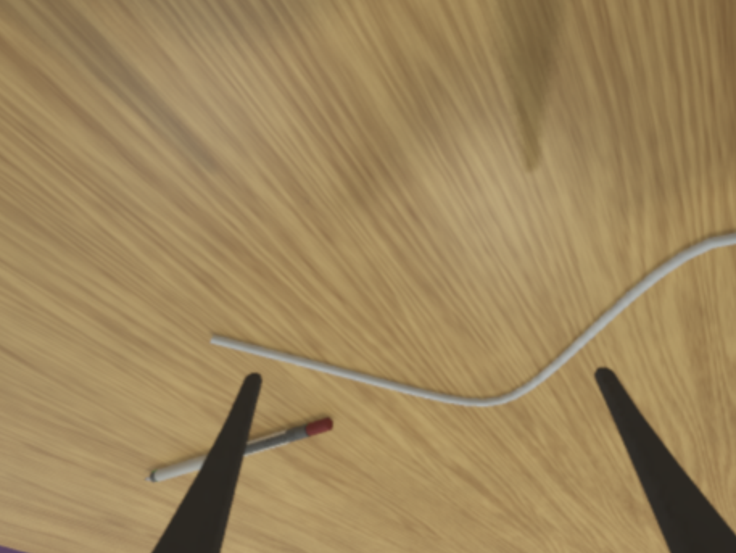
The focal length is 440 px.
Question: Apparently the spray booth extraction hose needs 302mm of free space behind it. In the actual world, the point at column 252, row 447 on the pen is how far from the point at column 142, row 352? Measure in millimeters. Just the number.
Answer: 89

